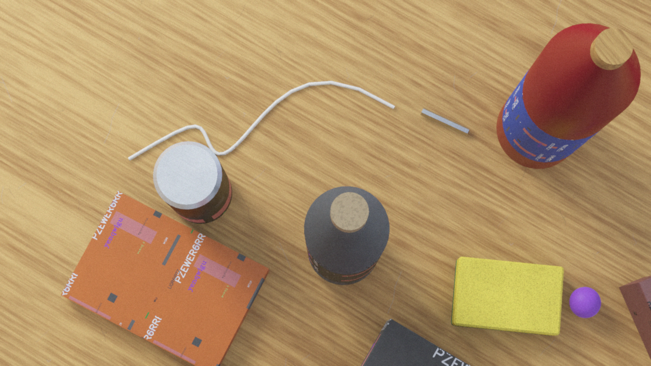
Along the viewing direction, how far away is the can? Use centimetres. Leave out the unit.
102
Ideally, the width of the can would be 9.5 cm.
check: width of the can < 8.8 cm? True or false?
True.
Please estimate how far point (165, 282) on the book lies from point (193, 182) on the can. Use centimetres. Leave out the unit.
13.9
